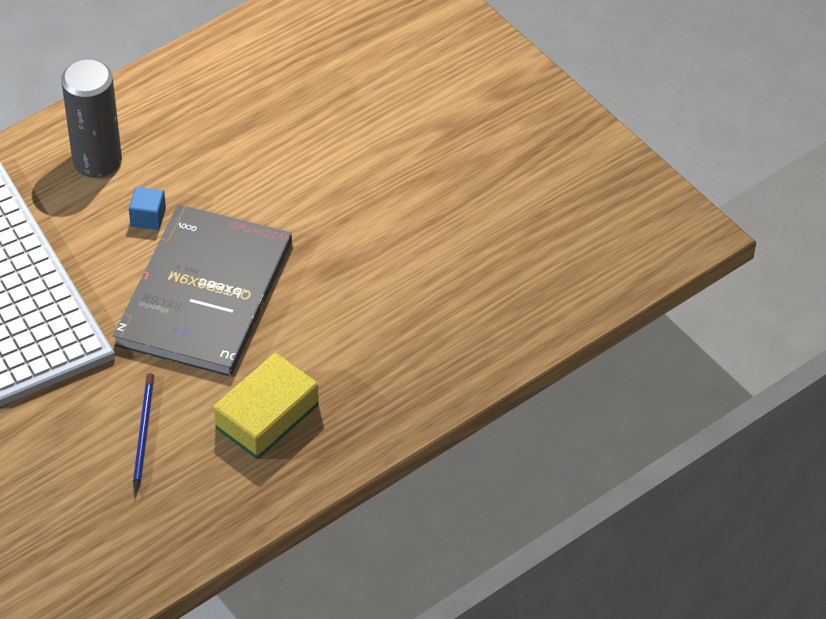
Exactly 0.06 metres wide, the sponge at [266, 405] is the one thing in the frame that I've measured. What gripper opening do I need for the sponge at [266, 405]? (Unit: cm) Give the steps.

True size ≈ 6.0 cm (given)
Answer: 6.0 cm
